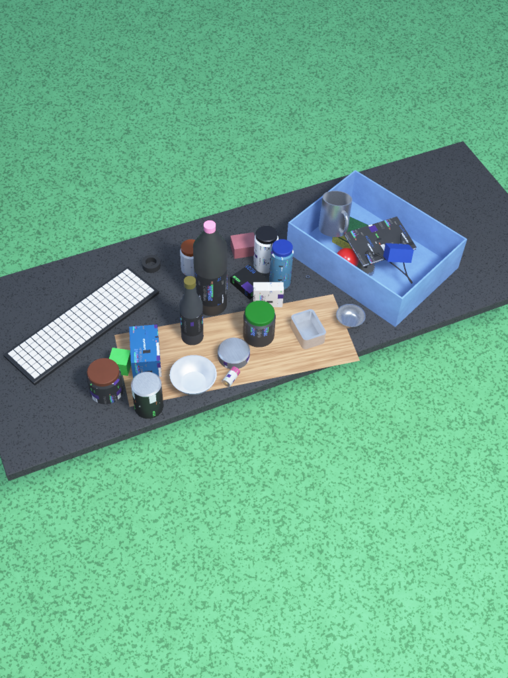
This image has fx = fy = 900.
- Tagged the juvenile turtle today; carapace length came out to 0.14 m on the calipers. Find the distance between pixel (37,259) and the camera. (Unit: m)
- 3.61 m or so.
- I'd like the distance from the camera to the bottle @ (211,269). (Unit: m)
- It's about 2.31 m away.
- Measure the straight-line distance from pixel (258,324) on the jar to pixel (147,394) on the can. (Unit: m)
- ~0.35 m
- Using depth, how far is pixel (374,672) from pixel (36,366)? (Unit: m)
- That's roughly 1.34 m.
